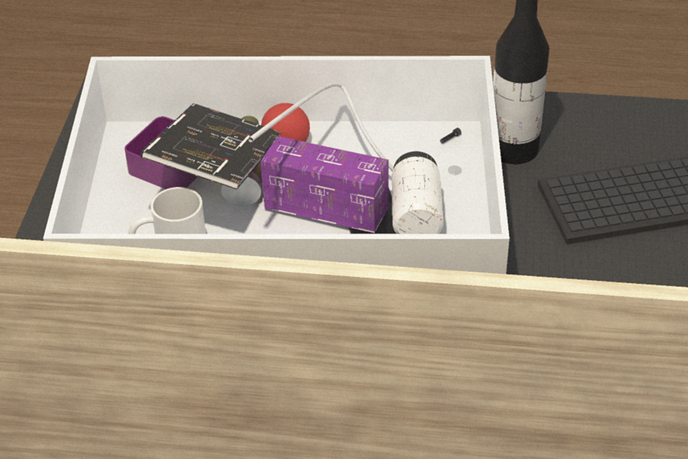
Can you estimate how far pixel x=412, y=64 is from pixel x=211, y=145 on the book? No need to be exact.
about 0.4 m
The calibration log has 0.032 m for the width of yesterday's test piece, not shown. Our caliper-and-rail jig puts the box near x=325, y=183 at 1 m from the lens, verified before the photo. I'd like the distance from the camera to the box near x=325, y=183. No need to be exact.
1 m
